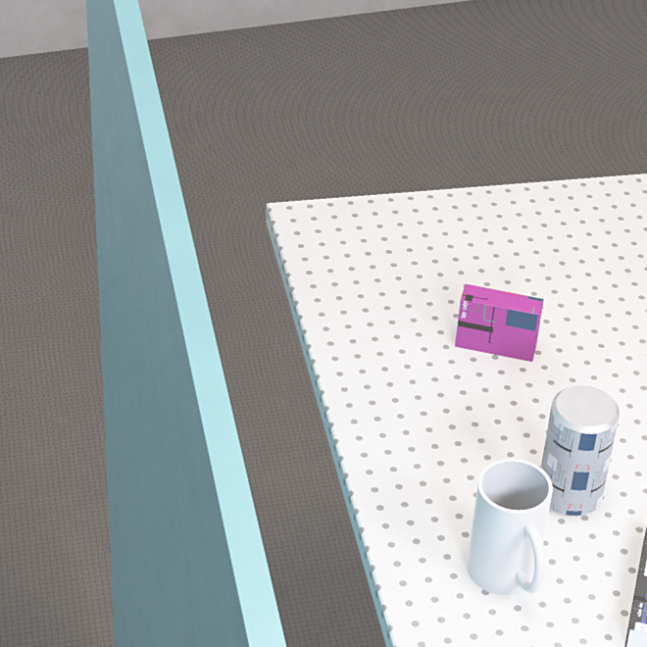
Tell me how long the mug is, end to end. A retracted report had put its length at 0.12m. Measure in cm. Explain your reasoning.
Depth ~ 163.9 cm
Endpoints: (503, 594), (515, 459)
Size in the image = sqrt((515 - 503)**2 + (594 - 459)**2) = 136 px
Focal length ~ 1760 px
Actual size = depth * size in the image / focal length = 163.9 * 136 / 1760 = 12.7 cm
